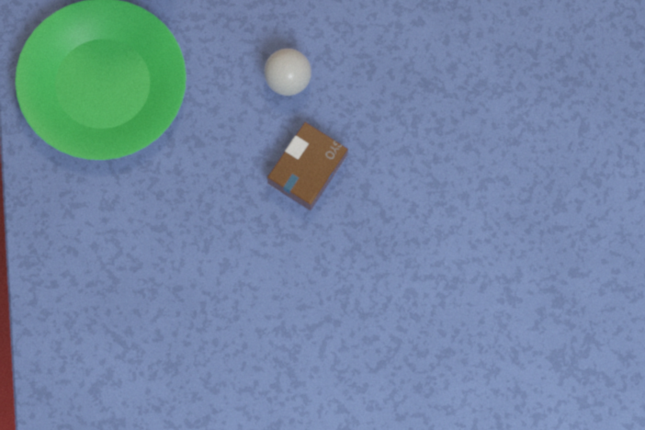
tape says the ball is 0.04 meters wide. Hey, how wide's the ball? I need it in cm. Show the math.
Actual size = 4.0 cm, as given
So the width is 4.0 cm.
